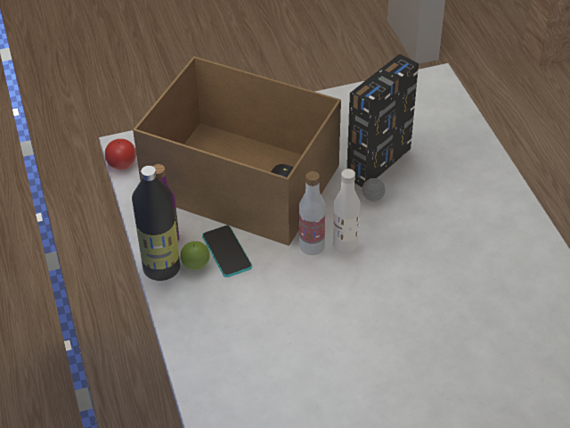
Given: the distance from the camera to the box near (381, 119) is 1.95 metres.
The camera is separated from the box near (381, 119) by 1.95 metres.
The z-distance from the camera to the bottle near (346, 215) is 1.86 metres.
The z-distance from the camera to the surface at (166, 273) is 1.88 metres.
